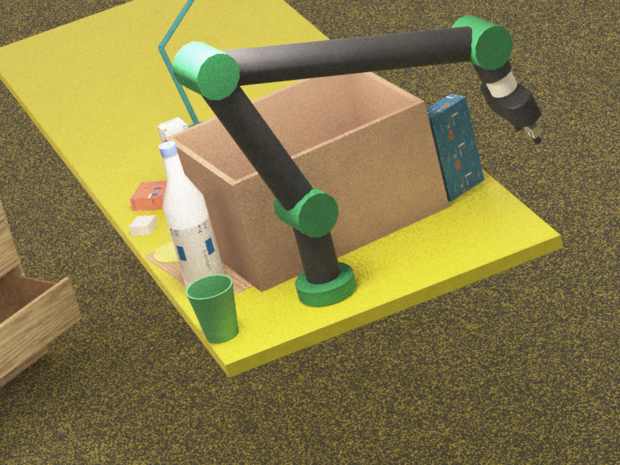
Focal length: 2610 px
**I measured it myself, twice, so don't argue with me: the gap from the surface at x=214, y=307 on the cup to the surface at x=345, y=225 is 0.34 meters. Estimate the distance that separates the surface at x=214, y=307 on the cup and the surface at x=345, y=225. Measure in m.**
It comes to 0.34m.

